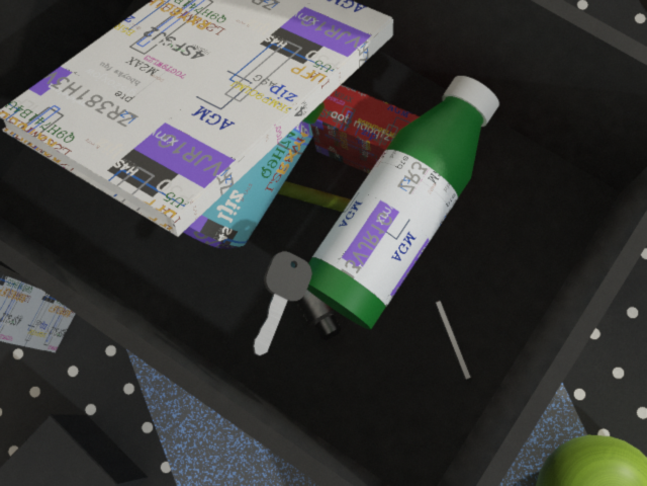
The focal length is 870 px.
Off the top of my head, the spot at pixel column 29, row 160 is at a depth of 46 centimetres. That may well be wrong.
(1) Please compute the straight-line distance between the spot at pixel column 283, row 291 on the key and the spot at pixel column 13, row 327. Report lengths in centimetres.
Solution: 17.3 centimetres.
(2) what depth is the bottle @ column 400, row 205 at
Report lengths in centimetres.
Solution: 46.3 centimetres.
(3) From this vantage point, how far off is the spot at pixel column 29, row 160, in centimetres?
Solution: 61 centimetres.
